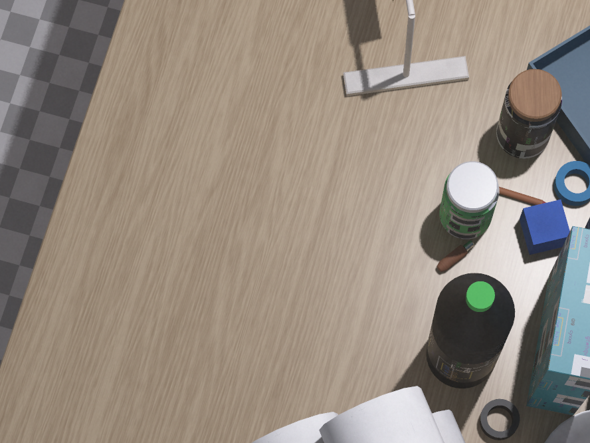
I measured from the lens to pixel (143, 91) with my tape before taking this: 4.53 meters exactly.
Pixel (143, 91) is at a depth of 4.53 meters.
